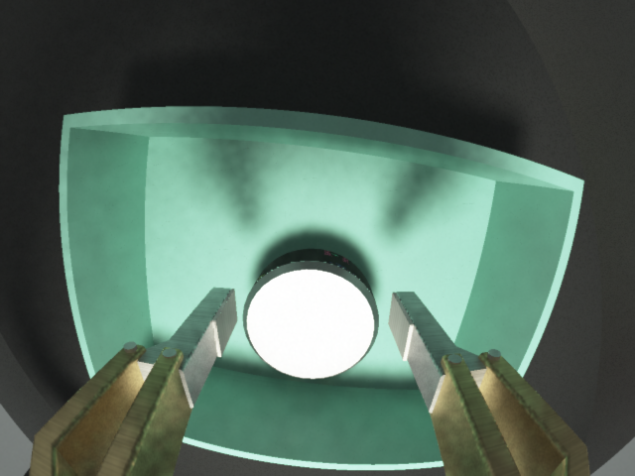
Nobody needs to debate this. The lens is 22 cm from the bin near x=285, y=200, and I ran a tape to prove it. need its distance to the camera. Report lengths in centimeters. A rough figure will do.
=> 22 cm
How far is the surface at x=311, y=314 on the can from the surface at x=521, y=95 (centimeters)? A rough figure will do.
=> 26 cm
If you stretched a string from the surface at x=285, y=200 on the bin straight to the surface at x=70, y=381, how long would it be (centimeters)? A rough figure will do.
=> 42 cm
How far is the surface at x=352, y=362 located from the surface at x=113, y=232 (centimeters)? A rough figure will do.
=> 20 cm
